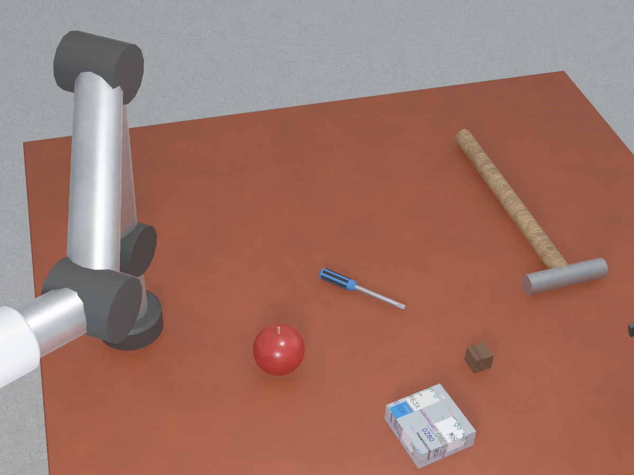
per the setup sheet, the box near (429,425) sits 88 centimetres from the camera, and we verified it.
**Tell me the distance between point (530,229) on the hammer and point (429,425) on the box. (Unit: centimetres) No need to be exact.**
31 centimetres

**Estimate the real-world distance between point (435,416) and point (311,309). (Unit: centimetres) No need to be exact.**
19 centimetres

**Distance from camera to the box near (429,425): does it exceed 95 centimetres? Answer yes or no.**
No.

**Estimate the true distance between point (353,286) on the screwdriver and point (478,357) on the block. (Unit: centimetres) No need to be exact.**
16 centimetres

